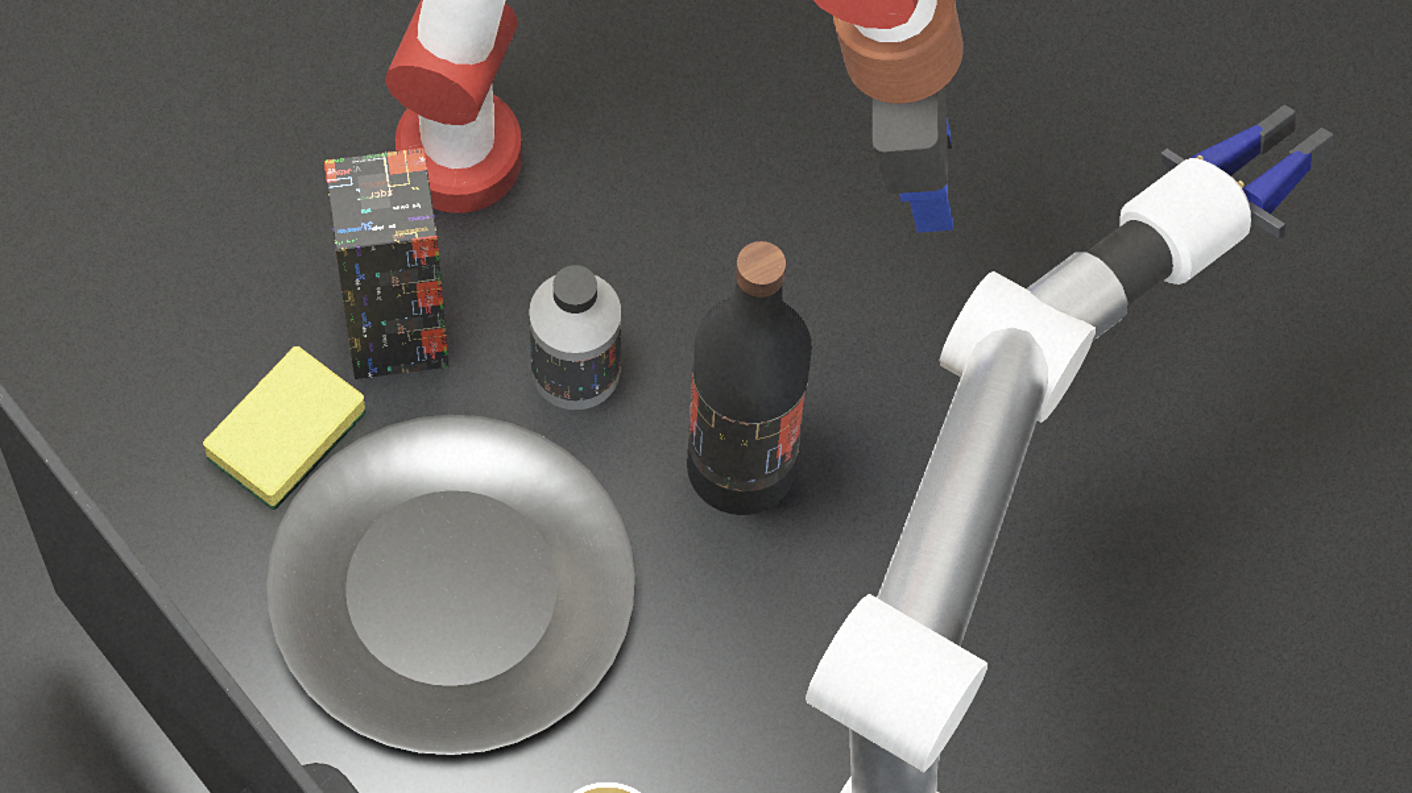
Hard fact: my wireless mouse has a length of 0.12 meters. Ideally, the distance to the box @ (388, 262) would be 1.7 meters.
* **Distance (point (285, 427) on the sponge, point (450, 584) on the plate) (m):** 0.16
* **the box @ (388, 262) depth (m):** 2.22
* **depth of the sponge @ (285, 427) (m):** 2.32
